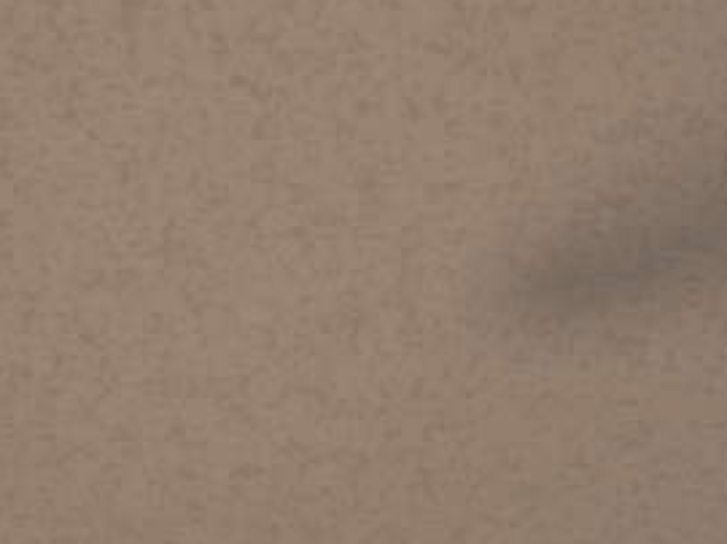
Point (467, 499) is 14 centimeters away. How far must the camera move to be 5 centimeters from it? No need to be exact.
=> 9 centimeters.
